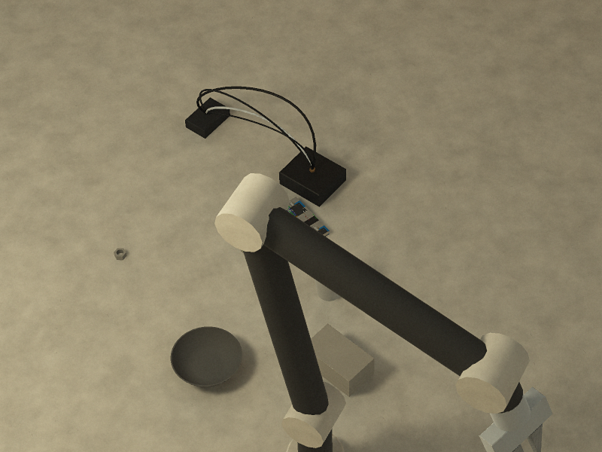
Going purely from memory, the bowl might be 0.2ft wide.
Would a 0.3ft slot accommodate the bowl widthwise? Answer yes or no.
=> no
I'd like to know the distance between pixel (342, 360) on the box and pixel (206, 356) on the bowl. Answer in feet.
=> 1ft
